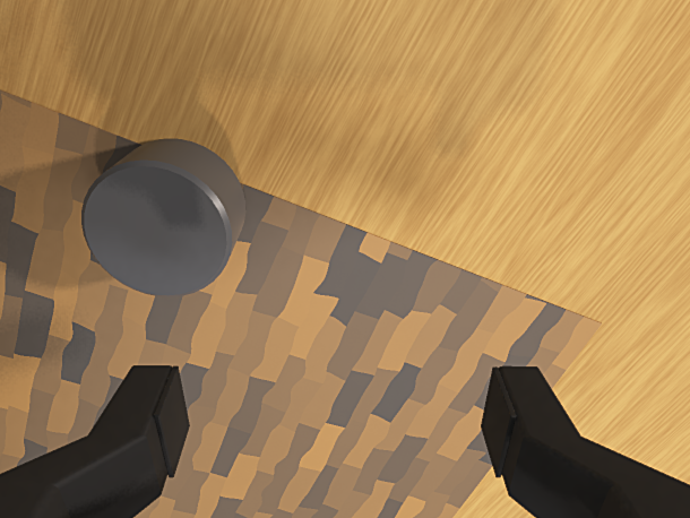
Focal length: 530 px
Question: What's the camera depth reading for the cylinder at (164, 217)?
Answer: Roughly 15.4 centimetres from the viewpoint.

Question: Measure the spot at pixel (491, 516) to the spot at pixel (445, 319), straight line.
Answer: Around 11.7 centimetres.

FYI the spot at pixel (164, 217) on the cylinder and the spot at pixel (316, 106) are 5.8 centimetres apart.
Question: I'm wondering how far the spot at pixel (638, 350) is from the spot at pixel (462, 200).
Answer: Straight line: 9.8 centimetres.

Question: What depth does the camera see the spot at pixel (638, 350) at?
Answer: The depth is 21 centimetres.

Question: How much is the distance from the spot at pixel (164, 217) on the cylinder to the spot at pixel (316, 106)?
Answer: You said it's 5.8 centimetres.

